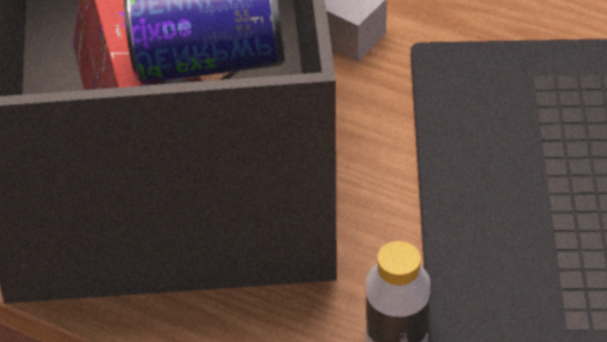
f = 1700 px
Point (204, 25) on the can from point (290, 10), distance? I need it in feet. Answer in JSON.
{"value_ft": 1.1}
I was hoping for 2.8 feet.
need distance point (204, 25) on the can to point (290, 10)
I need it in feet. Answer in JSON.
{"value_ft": 1.1}
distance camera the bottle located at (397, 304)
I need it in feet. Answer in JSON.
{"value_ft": 4}
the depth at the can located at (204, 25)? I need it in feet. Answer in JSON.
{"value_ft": 4}
